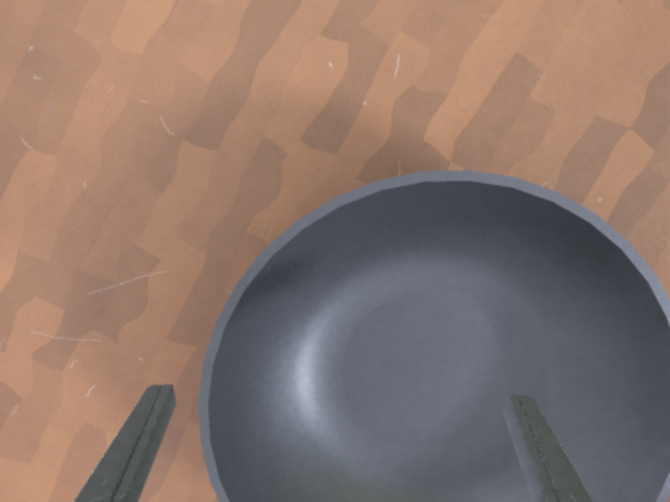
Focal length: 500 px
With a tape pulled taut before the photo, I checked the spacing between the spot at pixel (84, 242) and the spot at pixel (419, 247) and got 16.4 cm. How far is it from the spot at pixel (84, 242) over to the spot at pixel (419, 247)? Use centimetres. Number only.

16.4

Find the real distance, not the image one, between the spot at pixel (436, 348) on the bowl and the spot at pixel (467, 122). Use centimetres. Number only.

11.1

